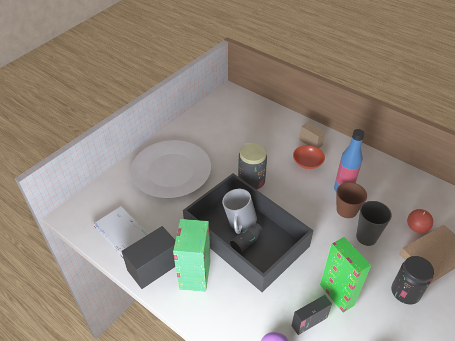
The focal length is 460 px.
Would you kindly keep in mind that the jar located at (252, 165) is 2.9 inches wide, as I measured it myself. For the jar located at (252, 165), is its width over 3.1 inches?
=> no
